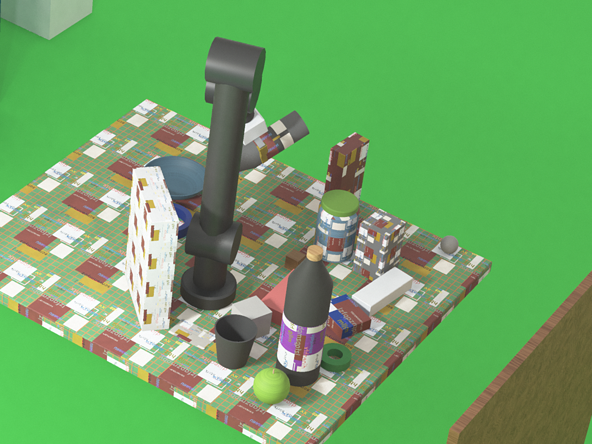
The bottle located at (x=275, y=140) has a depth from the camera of 428 centimeters.
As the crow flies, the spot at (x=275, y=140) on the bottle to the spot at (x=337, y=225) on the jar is 24 centimeters.
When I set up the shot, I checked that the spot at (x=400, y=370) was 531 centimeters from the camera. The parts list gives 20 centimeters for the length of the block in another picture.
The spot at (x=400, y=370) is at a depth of 531 centimeters.
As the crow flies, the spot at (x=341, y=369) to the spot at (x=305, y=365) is 11 centimeters.
